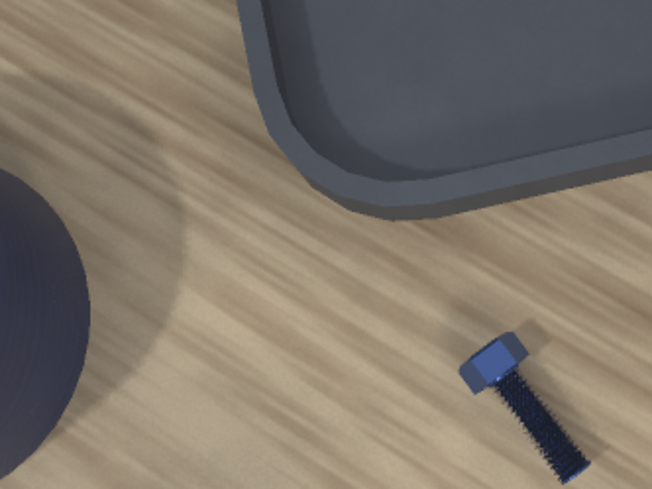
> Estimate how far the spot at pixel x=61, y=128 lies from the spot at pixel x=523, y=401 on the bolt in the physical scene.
about 15.4 centimetres
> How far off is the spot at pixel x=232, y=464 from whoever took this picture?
about 25.2 centimetres
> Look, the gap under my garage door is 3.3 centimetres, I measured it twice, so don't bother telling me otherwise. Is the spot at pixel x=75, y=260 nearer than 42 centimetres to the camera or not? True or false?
true
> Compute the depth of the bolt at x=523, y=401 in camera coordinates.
about 23 centimetres
